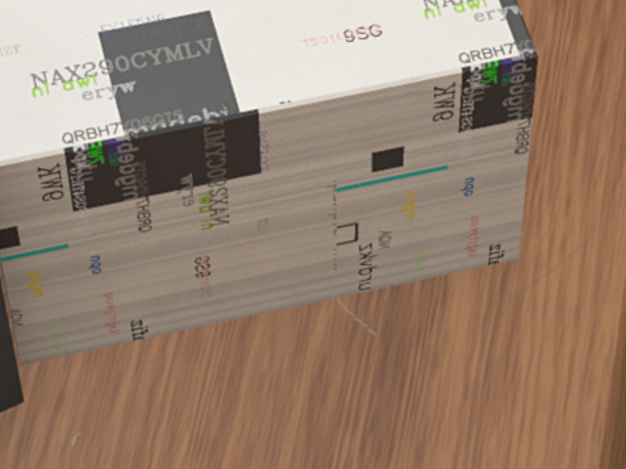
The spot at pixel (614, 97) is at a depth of 665 mm.
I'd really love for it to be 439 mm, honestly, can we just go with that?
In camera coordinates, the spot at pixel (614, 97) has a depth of 665 mm.
